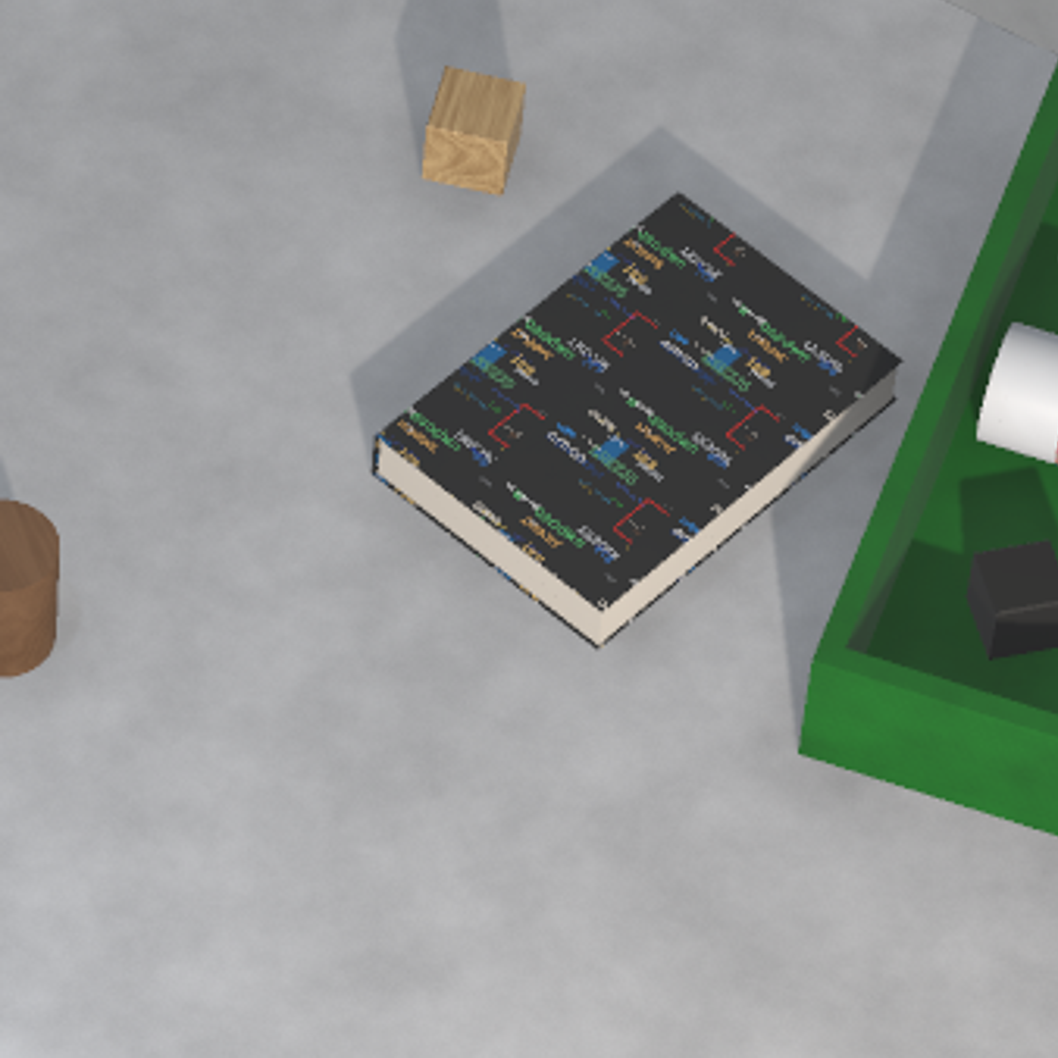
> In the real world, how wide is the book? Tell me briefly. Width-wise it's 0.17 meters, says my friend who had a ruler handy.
For the book, the width is 0.17 meters.
